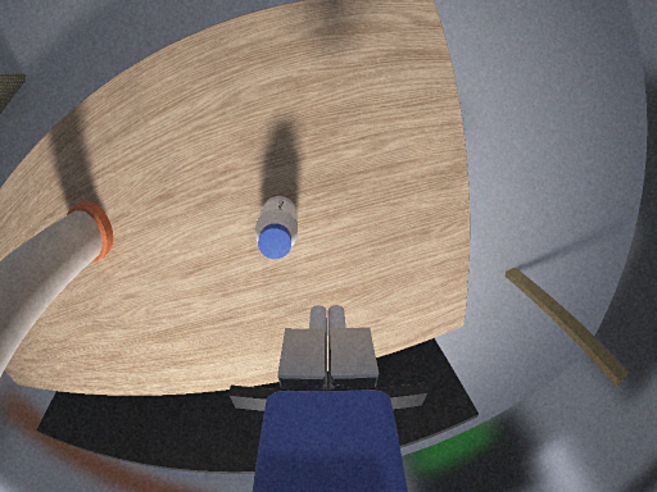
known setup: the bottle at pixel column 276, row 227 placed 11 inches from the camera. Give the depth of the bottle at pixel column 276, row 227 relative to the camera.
11 inches.
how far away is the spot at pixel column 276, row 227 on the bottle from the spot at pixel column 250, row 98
7.4 inches.
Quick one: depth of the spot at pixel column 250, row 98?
12 inches.
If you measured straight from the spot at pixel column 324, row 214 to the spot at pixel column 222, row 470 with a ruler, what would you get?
31.3 inches.
